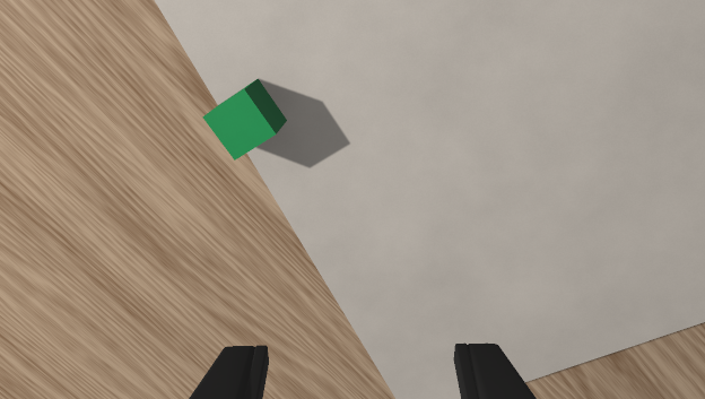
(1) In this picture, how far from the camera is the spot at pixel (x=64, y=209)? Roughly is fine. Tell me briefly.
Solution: 38 centimeters.
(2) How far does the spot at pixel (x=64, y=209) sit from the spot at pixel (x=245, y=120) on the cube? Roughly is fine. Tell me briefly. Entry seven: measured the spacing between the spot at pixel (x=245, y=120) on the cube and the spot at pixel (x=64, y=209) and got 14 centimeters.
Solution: Using the given value, 14 centimeters.
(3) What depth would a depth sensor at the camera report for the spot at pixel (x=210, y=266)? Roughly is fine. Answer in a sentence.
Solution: The depth is 35 centimeters.
